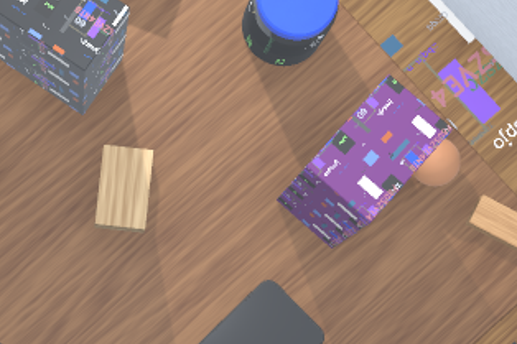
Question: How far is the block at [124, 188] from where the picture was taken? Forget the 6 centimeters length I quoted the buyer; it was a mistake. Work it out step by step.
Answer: Actual span ≈ 7.1 cm
Opposite edges: (119, 230), (128, 148)
Span in pixels = sqrt((128 - 119)^2 + (230 - 148)^2) = 82 px
Focal length ≈ 1570 px
Distance from the camera = focal length * actual span / span in pixels = 1570 * 7.1 / 82 = 135.9 cm
